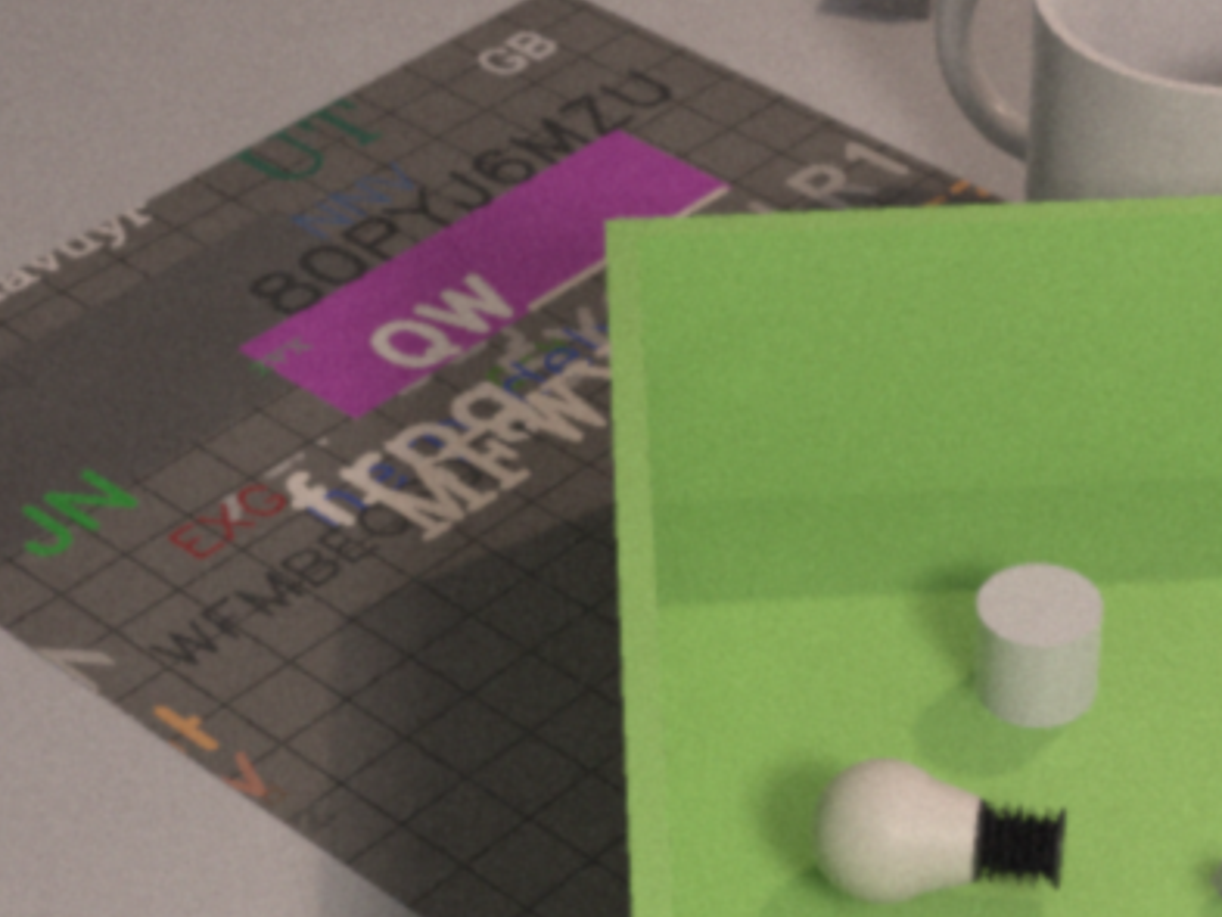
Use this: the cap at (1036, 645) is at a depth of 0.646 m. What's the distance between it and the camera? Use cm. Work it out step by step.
Depth = 64.6 cm (as stated)
So the depth is 64.6 cm.
